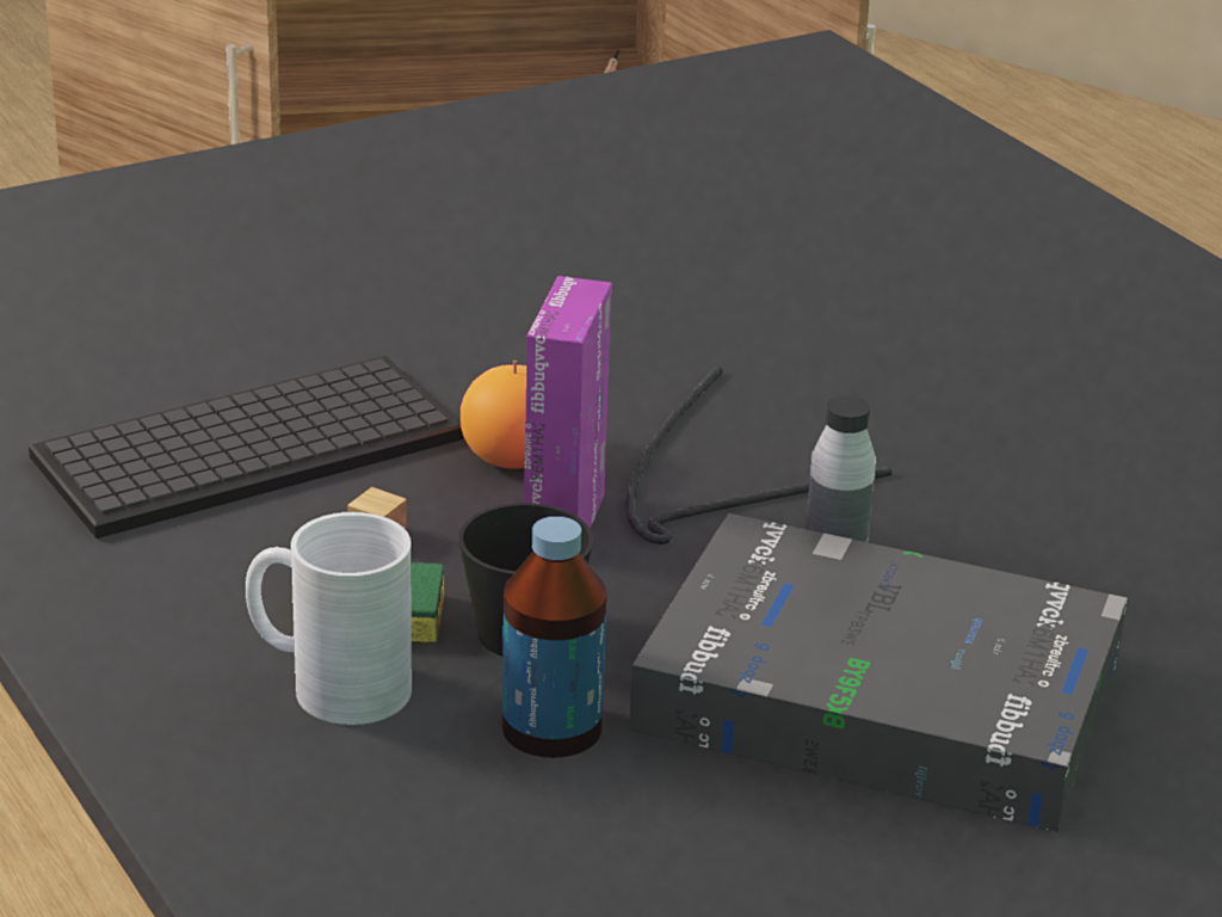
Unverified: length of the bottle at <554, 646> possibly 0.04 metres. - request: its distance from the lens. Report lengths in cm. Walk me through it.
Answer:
Real size ≈ 16.0 cm
Edges: (552, 757), (557, 517)
Size in pixels = √((557 − 552)² + (757 − 517)²) = 240 px
Focal length ≈ 2670 px
Depth = focal length × real size ÷ size in pixels = 2670 × 16.0 ÷ 240 = 178.0 cm
